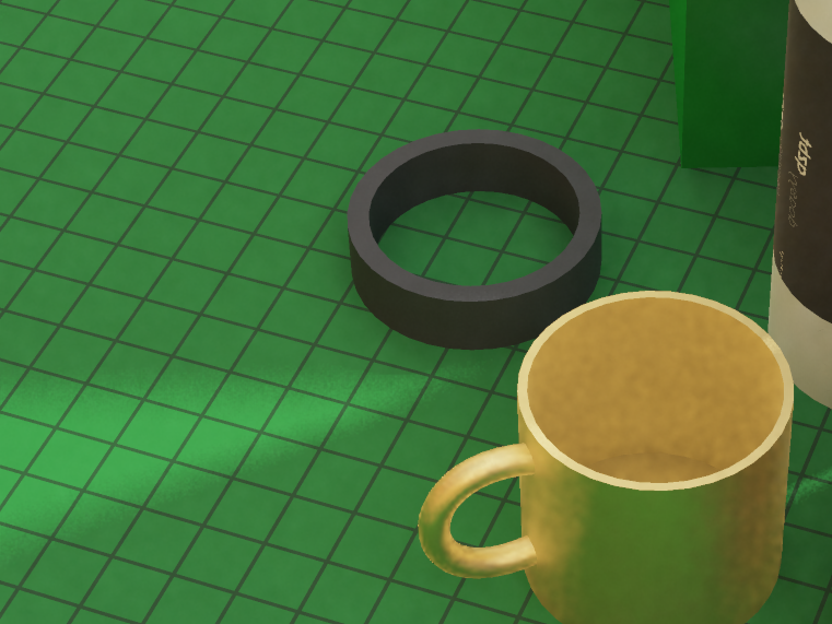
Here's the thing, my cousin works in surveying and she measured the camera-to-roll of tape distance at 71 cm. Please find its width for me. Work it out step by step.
Depth = 71.0 cm, as given
Edge pixels: (349, 239), (600, 239)
Apparent size = 600 - 349 = 251 px
Focal length: about 2660 px
True size = depth * apparent size / focal length = 71.0 * 251 / 2660 = 6.7 cm
